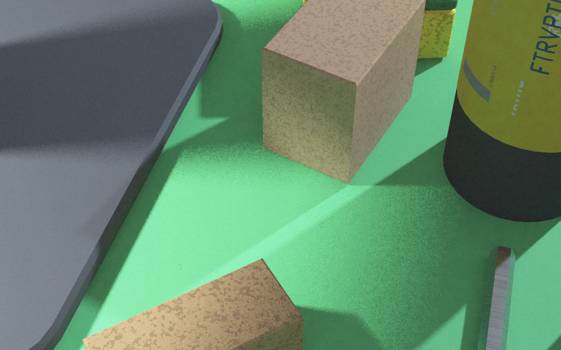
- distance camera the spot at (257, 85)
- 411 millimeters
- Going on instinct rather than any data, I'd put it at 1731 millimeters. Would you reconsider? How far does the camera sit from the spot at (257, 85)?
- 411 millimeters
